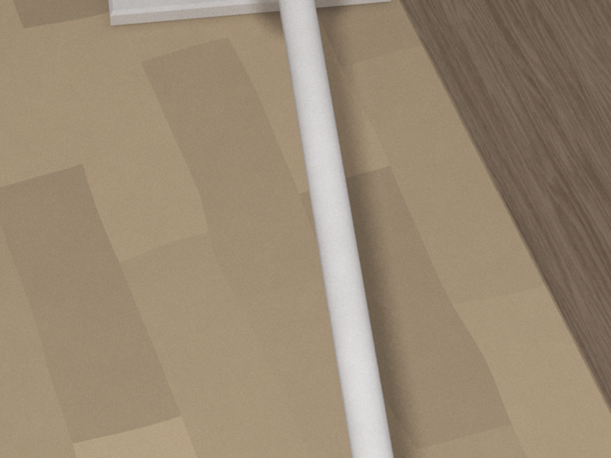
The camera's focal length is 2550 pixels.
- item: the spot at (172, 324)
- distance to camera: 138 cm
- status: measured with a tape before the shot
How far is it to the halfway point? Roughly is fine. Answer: 69 cm.
